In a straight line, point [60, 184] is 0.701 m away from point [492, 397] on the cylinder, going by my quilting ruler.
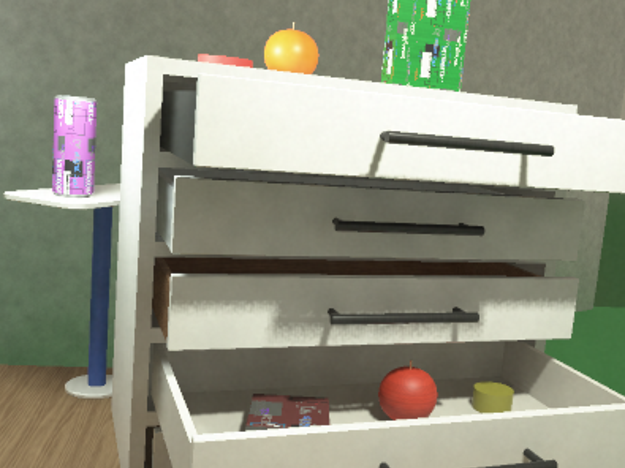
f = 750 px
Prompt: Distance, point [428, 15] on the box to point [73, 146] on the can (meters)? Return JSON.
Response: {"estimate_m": 0.554}

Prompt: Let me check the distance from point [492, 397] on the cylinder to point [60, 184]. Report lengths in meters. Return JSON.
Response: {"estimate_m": 0.701}

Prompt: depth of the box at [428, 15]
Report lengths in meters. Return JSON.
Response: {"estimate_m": 0.985}

